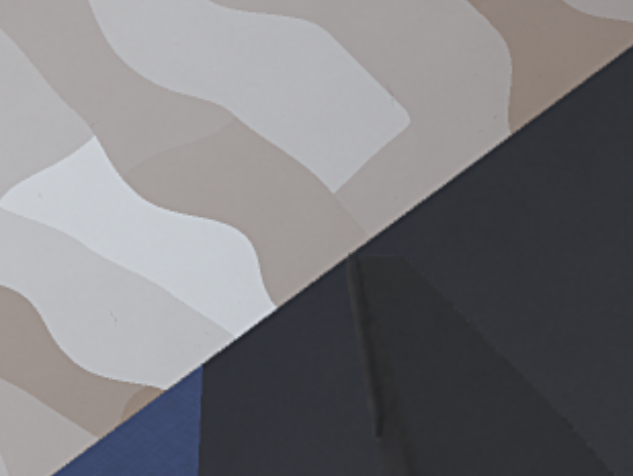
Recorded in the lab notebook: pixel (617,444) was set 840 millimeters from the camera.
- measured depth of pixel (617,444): 840 millimeters
